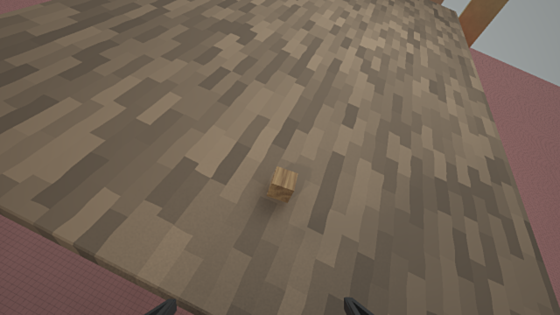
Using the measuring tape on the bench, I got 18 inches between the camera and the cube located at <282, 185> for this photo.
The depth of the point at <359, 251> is 18.1 inches.
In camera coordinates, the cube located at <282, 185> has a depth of 18 inches.
